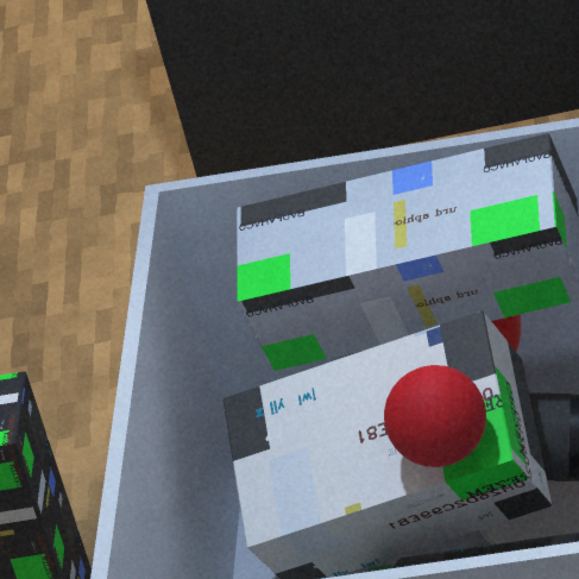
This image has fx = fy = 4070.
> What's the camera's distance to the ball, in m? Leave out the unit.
2.22
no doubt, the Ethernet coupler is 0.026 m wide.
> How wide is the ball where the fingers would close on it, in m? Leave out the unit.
0.06
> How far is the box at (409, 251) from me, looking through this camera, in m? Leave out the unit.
2.3
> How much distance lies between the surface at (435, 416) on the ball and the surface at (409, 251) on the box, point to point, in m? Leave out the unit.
0.13
